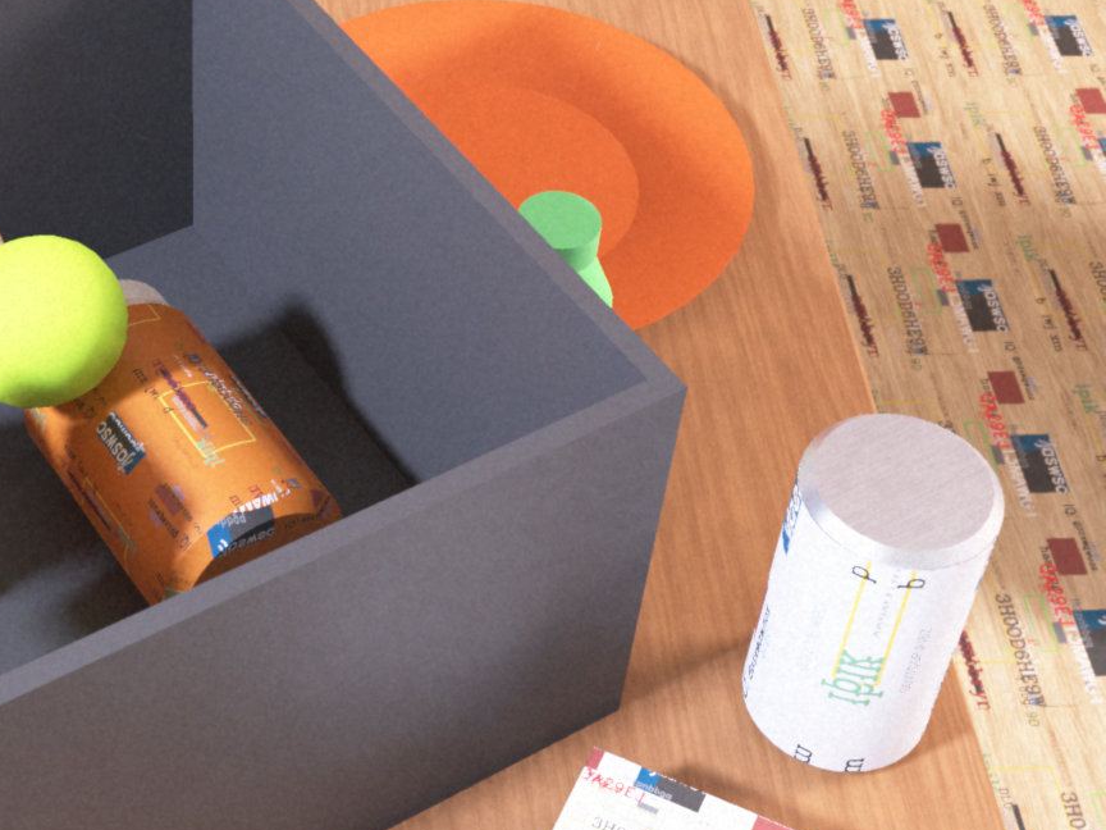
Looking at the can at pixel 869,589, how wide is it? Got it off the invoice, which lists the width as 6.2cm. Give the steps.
Actual size = 6.2 cm (from the question)
There's nothing to calculate: the width is 6.2 cm.
